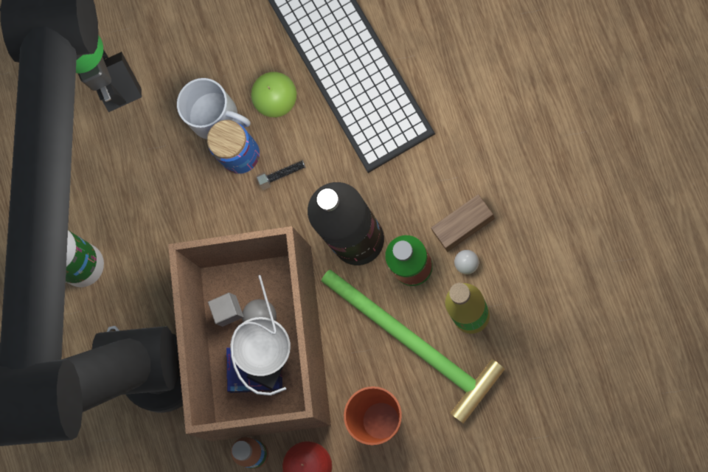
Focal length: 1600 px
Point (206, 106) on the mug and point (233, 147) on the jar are 0.5ft apart.
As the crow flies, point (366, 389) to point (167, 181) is 1.7ft.
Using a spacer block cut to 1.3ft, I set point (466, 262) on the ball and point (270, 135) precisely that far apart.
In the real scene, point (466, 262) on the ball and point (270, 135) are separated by 1.3ft, point to point.
